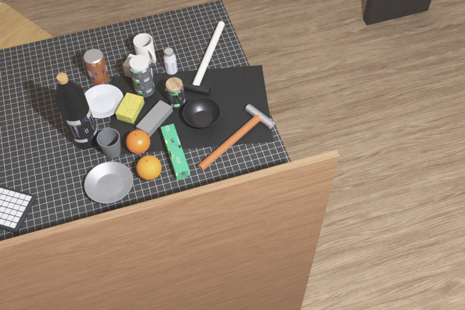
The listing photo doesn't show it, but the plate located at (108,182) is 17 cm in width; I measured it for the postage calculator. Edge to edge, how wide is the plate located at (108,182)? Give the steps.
Real size = 17.0 cm (from the question)
Answer: 17.0 cm
